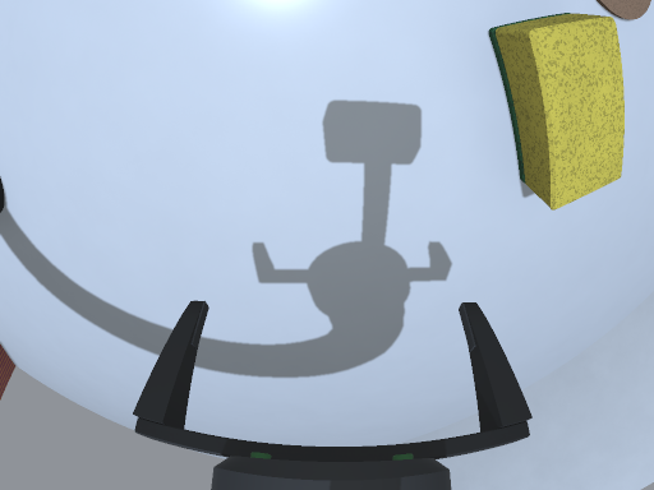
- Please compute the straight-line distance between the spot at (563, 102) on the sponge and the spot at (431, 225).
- The distance from the spot at (563, 102) on the sponge to the spot at (431, 225) is 11 cm.
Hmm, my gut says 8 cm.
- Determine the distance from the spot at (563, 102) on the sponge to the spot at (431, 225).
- The distance from the spot at (563, 102) on the sponge to the spot at (431, 225) is 11 cm.
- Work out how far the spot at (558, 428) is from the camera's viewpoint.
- Relative to the camera, the spot at (558, 428) sits at a depth of 34 cm.
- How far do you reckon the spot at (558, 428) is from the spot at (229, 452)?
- The vector from the spot at (558, 428) to the spot at (229, 452) has a length of 59 cm.
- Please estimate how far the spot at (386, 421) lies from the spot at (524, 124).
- Measured point to point, the spot at (386, 421) and the spot at (524, 124) are 48 cm apart.
